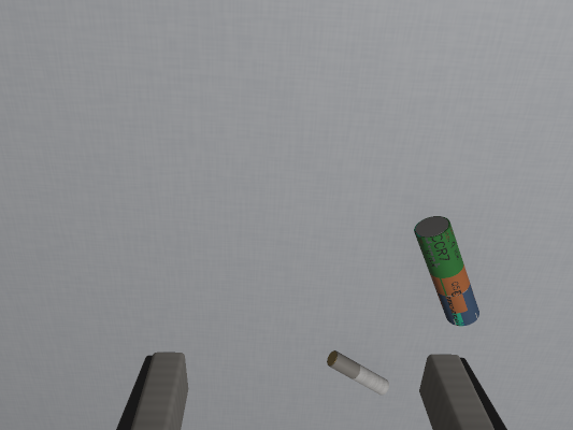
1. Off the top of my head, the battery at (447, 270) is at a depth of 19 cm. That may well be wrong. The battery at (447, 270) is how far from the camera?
23.7 cm
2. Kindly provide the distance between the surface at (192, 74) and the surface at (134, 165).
5.6 cm
